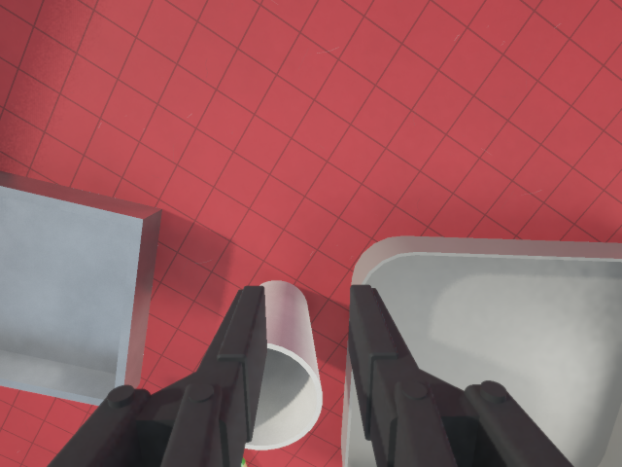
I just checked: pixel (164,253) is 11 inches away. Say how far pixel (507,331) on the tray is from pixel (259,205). 8.6 inches
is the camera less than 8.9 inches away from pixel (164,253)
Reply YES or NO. NO
